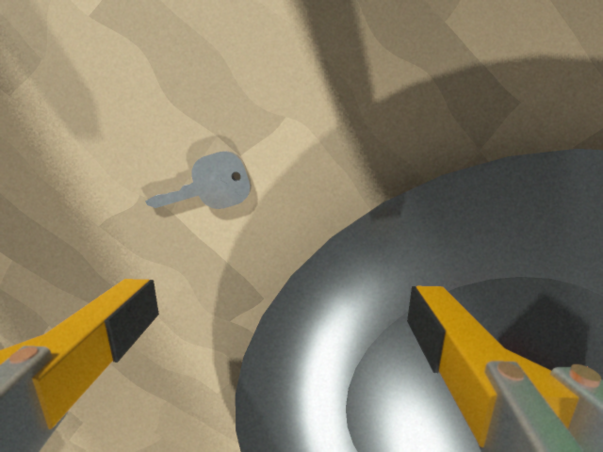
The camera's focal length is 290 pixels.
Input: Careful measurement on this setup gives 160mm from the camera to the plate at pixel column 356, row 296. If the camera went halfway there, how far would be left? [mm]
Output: It works out to 80mm.
